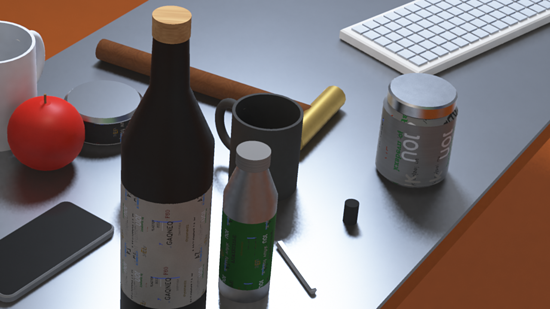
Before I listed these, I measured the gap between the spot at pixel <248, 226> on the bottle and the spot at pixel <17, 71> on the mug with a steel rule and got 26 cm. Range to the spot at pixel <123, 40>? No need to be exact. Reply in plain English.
It's 124 cm away.
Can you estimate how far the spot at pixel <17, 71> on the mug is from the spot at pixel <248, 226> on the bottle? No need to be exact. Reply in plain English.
Using the given value, 26 cm.
